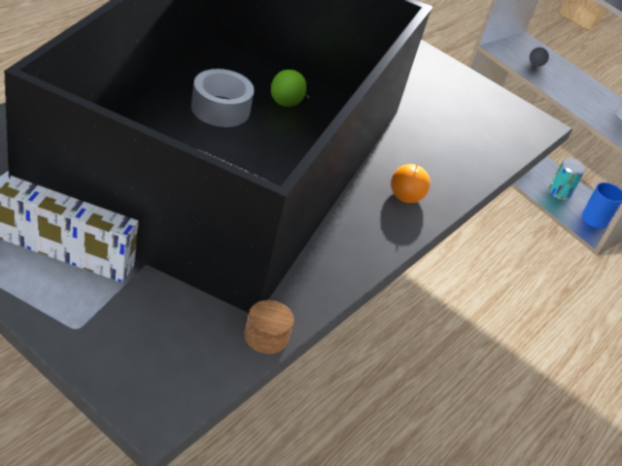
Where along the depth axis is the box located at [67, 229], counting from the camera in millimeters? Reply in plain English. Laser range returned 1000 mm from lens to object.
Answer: The distance from the camera to the box located at [67, 229] is 1000 mm.
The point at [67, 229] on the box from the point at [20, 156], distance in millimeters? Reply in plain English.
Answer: The point at [67, 229] on the box and the point at [20, 156] are 117 mm apart.
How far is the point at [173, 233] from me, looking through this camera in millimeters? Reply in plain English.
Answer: The depth of the point at [173, 233] is 1010 mm.
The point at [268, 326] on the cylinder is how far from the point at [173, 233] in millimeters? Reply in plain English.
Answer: The point at [268, 326] on the cylinder and the point at [173, 233] are 156 mm apart.
